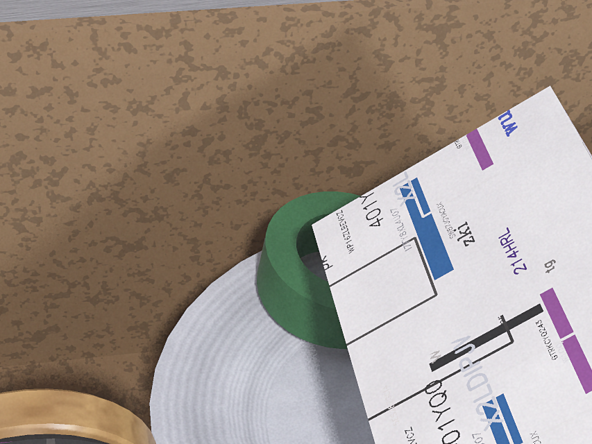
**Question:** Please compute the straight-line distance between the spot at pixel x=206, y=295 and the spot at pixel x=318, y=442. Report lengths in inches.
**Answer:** 2.6 in

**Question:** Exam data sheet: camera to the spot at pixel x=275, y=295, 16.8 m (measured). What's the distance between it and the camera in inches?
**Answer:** I think there's been a mix-up: it looks like 16.8 in, not 16.8 m.

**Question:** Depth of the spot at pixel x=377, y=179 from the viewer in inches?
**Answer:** 19.9 in

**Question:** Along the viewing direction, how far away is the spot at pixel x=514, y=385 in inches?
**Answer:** 12.2 in

